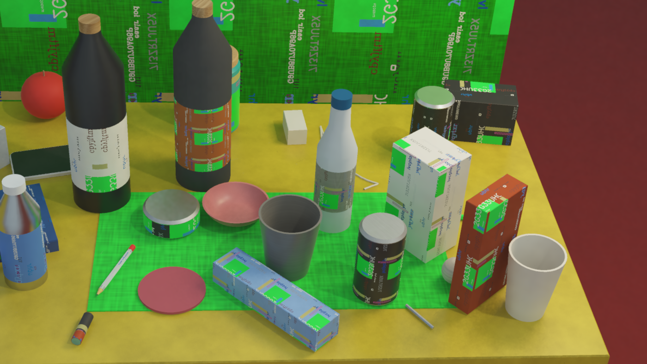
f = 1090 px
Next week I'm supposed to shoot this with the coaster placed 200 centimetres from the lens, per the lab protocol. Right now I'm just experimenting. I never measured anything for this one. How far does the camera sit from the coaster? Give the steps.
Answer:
Physical size ~ 9.5 cm
Endpoints: (137, 290), (205, 290)
Apparent size = 205 - 137 = 68 px
Depth = focal length * physical size / apparent size = 1090 * 9.5 / 68 = 152.3 cm
